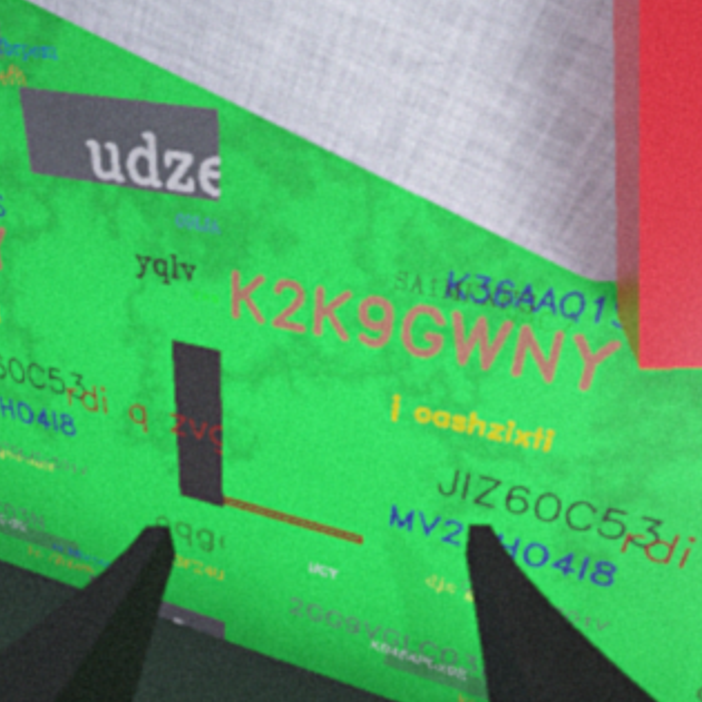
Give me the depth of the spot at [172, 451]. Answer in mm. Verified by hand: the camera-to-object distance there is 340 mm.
340 mm

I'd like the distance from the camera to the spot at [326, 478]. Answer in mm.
310 mm

